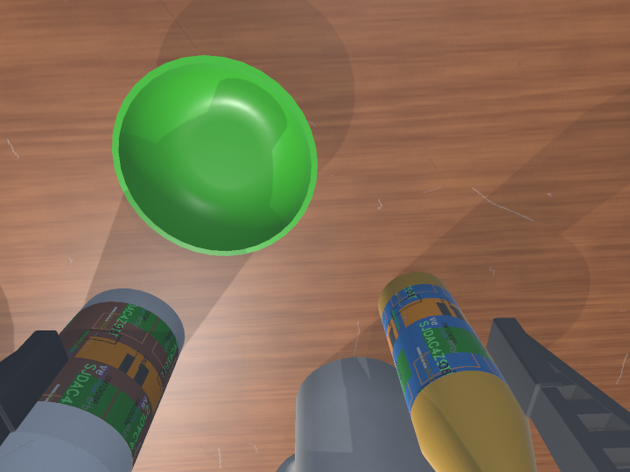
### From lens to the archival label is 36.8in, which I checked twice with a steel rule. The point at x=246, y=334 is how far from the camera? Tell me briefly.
It's about 10.5in away.

